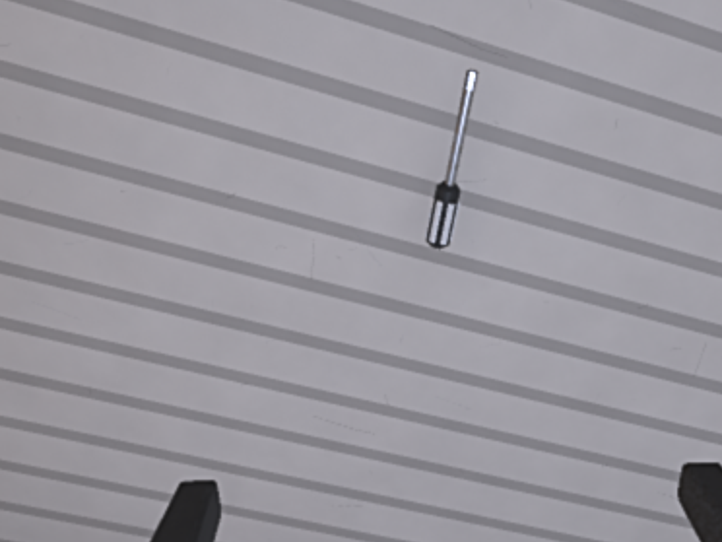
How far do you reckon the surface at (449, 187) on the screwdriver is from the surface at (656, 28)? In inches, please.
Looks like 5.6 inches.
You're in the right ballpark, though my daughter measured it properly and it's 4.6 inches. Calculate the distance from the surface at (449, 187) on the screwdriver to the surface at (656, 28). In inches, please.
I get 4.6 inches.
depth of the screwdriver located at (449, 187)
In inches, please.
13.5 inches from the camera.
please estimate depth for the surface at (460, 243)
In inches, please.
The camera is 14.5 inches from the surface at (460, 243).
